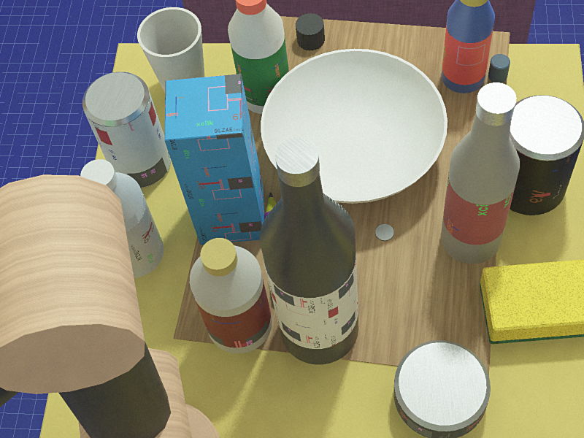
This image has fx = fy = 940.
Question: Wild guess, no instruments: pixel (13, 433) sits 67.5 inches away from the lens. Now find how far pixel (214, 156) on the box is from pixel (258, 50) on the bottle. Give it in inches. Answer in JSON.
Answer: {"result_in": 6.7}

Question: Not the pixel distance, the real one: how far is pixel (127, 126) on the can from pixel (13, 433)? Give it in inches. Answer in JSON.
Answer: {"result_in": 37.5}

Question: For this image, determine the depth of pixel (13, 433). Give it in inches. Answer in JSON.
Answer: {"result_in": 65.5}

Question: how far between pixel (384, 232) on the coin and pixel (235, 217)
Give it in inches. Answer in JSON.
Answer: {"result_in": 6}

